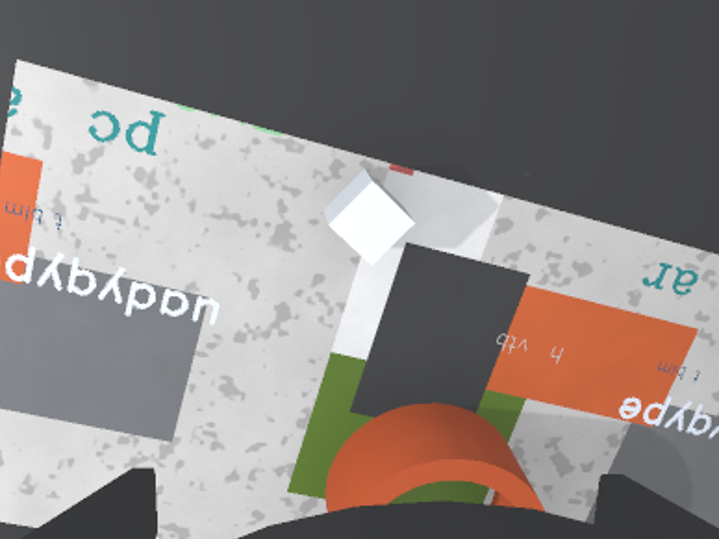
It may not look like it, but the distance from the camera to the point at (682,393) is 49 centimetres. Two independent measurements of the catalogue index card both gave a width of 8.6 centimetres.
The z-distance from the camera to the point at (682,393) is 49 centimetres.
